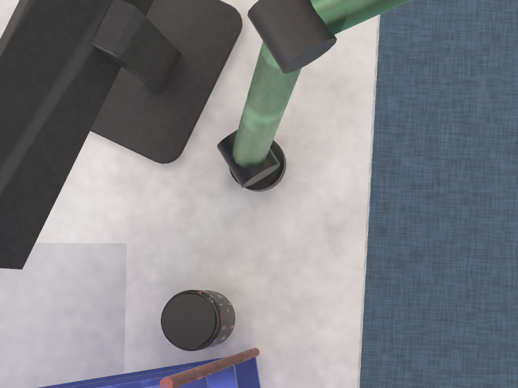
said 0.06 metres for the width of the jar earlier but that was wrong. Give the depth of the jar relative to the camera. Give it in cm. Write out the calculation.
Real span: about 6.8 cm
Edge pixels: (198, 290), (198, 350)
Span in pixels = 350 - 290 = 60 px
Focal length: about 1300 px
Distance from the camera = focal length * real span / span in pixels = 1300 * 6.8 / 60 = 147.3 cm
